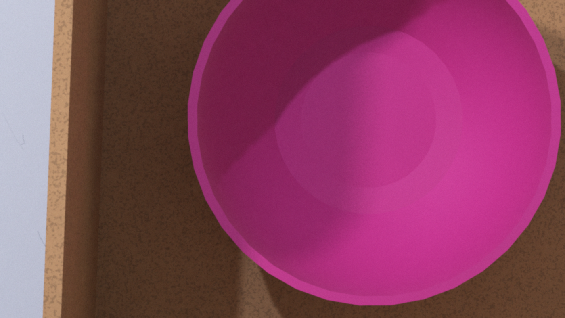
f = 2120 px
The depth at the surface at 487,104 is 71.8 centimeters.
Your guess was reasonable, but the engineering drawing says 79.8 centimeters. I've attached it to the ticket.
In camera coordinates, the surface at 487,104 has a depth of 79.8 centimeters.
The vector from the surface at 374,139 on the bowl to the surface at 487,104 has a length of 4.5 centimeters.
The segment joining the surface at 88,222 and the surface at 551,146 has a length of 16.8 centimeters.
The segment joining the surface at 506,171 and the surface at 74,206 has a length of 17 centimeters.
